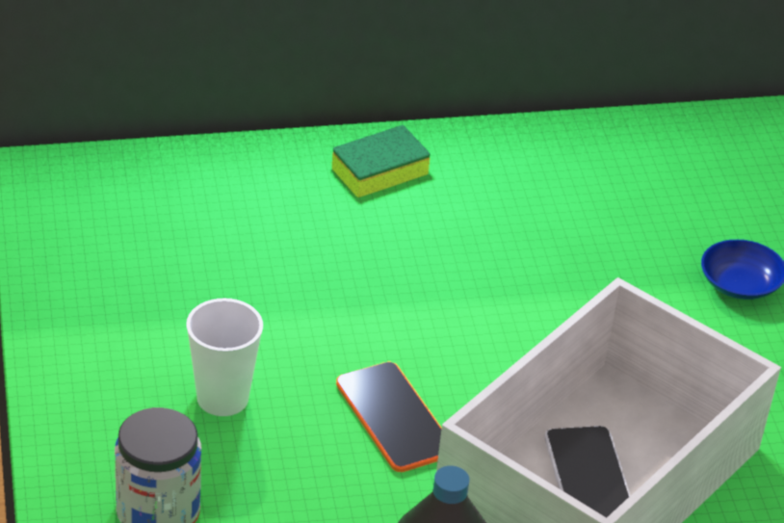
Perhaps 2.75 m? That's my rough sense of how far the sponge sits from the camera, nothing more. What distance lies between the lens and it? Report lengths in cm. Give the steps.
Physical size: about 10.9 cm
Endpoints: (337, 175), (423, 146)
Size in the image = sqrt((423 - 337)^2 + (175 - 146)^2) = 91 px
Focal length: about 2270 px
Distance = focal length * physical size / size in the image = 2270 * 10.9 / 91 = 271.9 cm
